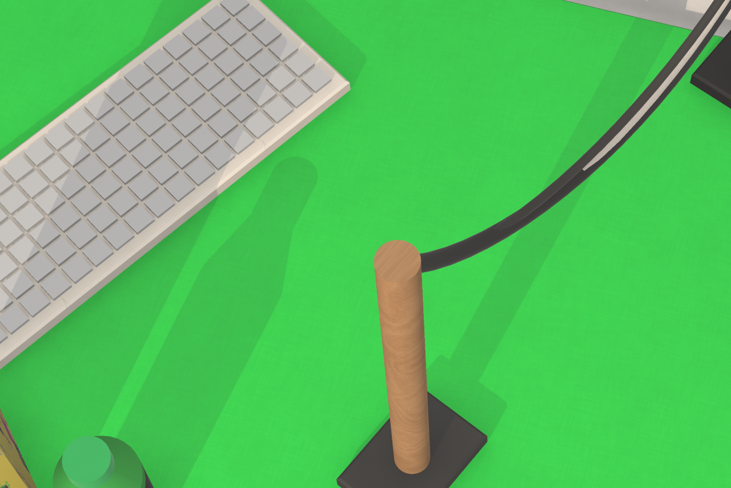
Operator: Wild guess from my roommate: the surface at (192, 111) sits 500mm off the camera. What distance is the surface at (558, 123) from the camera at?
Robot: Roughly 1267mm.
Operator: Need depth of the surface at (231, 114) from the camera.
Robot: Roughly 1268mm.
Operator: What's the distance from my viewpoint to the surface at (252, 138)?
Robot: Roughly 1254mm.
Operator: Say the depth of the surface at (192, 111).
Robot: Roughly 1271mm.
